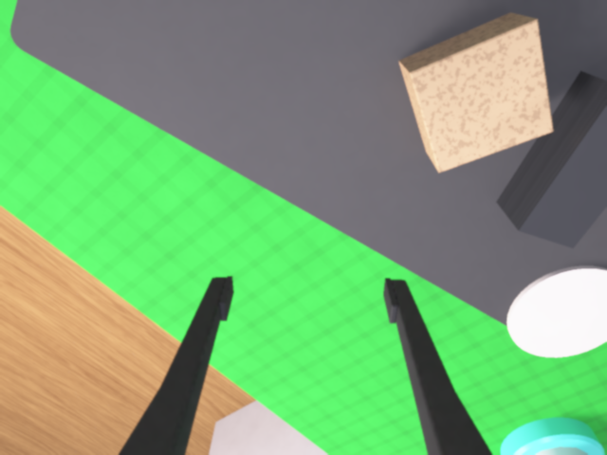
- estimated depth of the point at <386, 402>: 0.407 metres
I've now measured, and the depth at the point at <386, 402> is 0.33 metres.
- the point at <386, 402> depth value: 0.33 metres
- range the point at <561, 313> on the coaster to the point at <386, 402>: 0.139 metres
